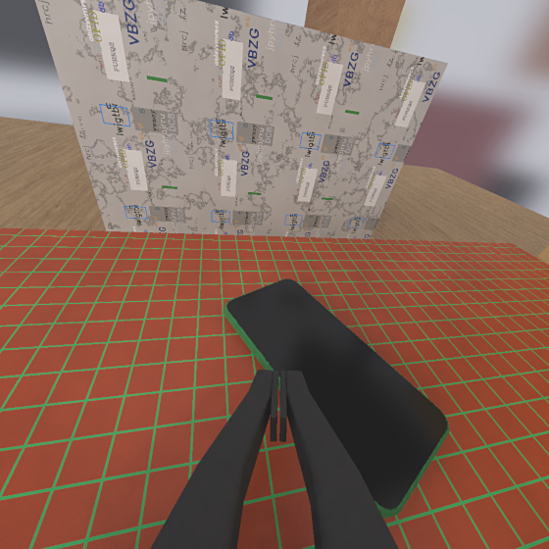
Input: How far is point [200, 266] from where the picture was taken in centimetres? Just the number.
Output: 23.6
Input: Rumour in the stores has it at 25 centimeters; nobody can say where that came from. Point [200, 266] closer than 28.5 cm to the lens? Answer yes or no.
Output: Yes
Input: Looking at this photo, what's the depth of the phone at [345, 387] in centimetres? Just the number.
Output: 15.2
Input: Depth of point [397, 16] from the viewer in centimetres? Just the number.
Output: 92.2
